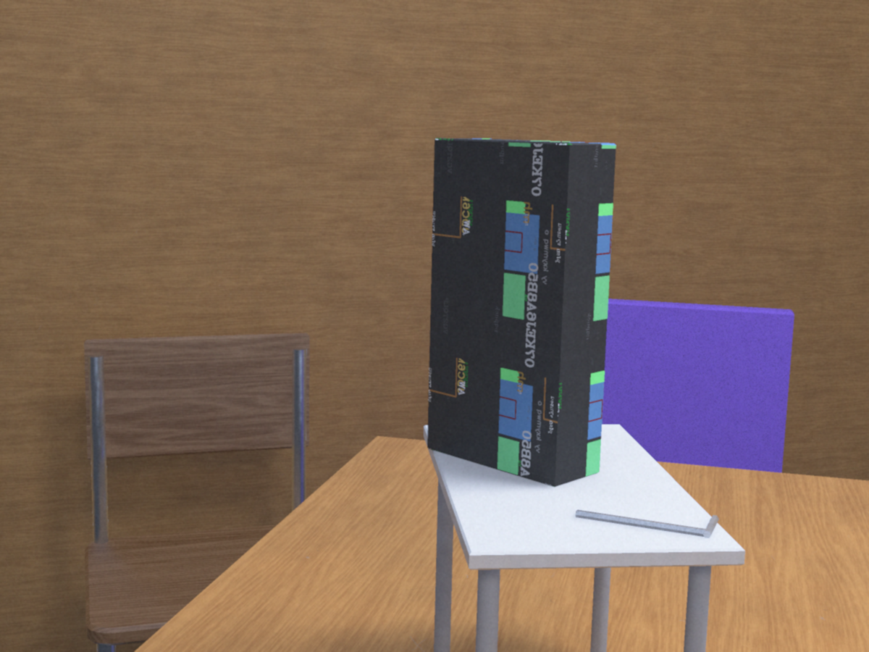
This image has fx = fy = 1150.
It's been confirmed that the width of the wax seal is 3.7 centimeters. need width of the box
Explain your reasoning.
Distance ≈ 60.7 cm
Opposite edges: (430, 309), (607, 315)
Apparent size = √((607 − 430)² + (315 − 309)²) = 177 px
True size = distance × apparent size / focal length = 60.7 × 177 / 1150 = 9.3 cm
